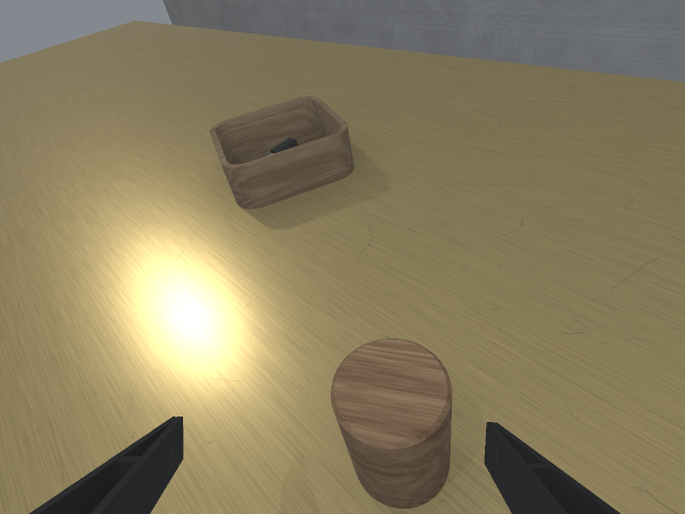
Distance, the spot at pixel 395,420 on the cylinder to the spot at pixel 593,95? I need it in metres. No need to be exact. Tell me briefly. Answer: Roughly 0.37 metres.
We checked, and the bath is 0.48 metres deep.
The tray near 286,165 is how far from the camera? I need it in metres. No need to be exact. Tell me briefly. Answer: The camera is 0.3 metres from the tray near 286,165.
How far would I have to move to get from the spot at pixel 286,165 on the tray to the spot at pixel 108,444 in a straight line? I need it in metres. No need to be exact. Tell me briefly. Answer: 0.2 metres or so.
